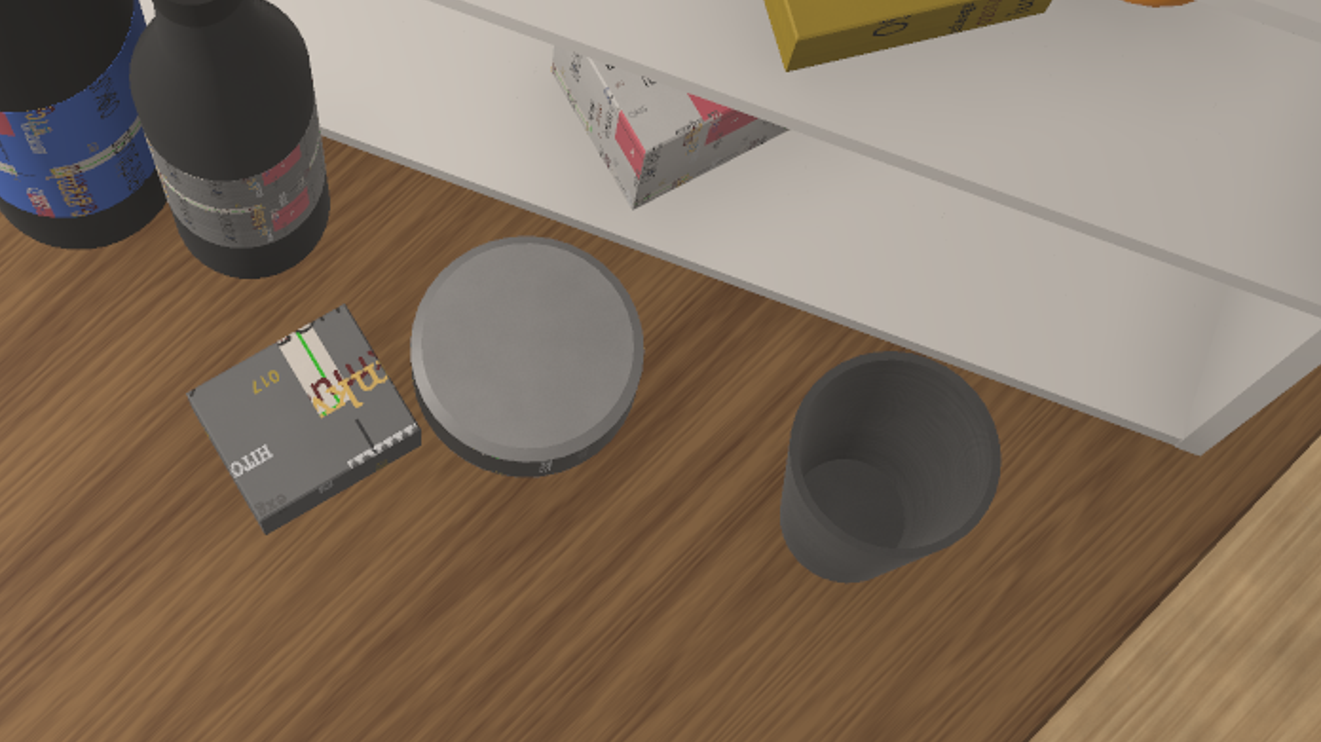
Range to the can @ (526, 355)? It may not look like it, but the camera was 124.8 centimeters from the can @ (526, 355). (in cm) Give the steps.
Depth = 124.8 cm, as given
Answer: 124.8 cm
